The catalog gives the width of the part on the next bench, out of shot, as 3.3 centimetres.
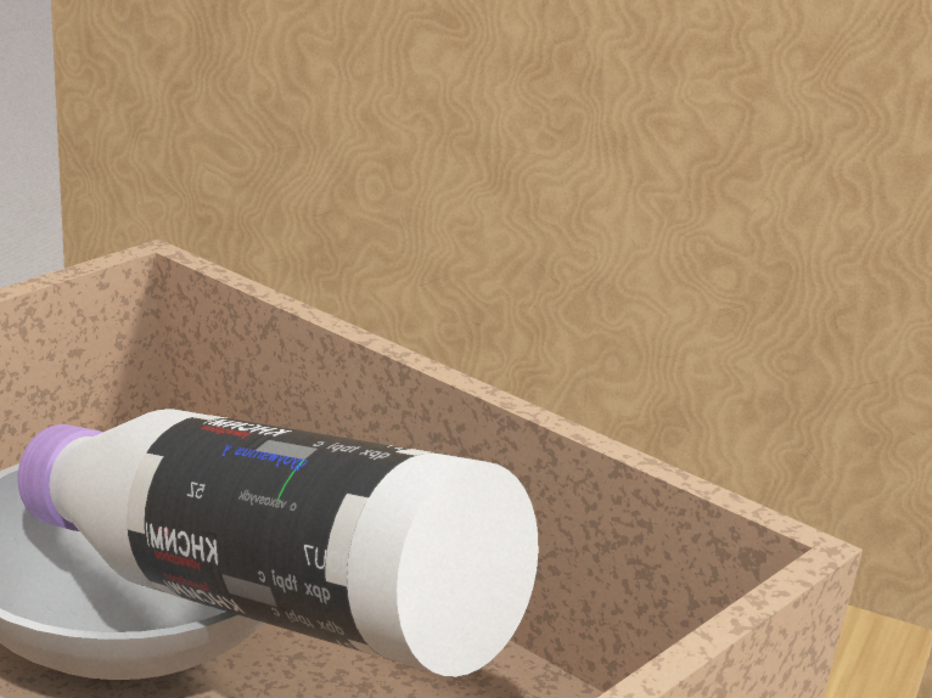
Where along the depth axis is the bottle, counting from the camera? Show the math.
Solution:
Actual size ≈ 4.8 cm
Opposite edges: (249, 618), (303, 430)
Apparent size = √((303 − 249)² + (618 − 430)²) = 196 px
Focal length ≈ 1570 px
Distance from the camera = focal length × actual size / apparent size = 1570 × 4.8 / 196 = 38.4 cm
